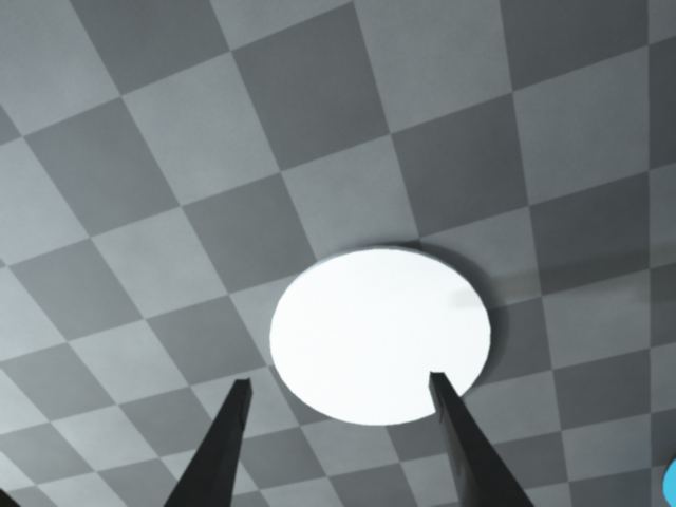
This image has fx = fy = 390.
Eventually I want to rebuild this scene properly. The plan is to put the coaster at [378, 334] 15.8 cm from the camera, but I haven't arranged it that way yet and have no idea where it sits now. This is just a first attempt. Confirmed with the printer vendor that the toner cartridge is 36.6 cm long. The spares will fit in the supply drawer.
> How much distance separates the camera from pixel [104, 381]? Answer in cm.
approx. 20.2 centimeters
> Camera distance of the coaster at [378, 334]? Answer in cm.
approx. 17.8 centimeters
